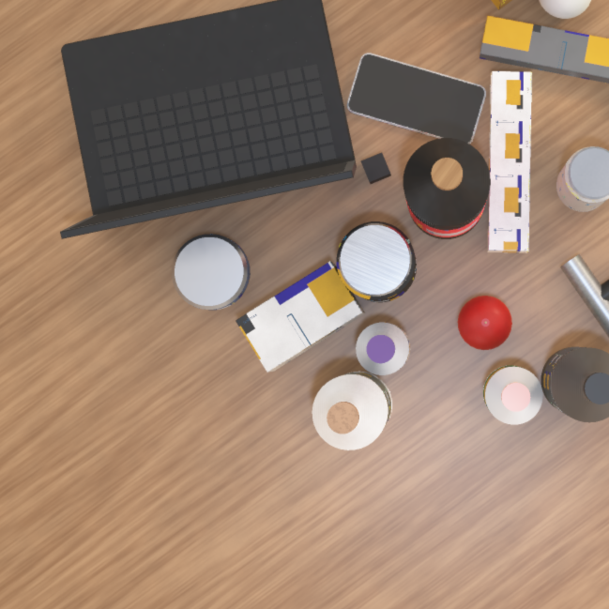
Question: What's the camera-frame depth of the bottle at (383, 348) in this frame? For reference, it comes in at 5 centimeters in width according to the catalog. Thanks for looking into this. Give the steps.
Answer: Physical span = 5.0 cm (your figure)
Edge pixels: (356, 349), (409, 349)
Apparent span = 409 - 356 = 53 px
Focal length: about 1600 px
Depth = focal length * physical span / apparent span = 1600 * 5.0 / 53 = 150.9 cm
